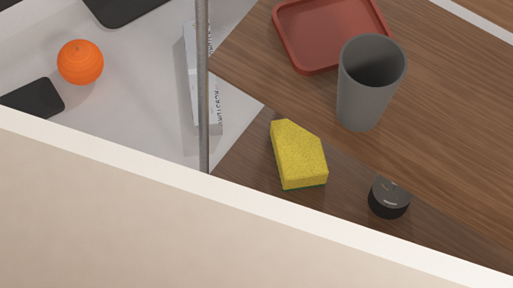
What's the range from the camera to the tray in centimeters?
100.2 cm
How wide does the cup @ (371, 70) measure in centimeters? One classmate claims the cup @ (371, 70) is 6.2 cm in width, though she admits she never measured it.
6.4 cm
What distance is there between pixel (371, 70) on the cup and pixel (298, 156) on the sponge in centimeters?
32.3 cm
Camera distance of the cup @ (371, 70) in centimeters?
92.1 cm
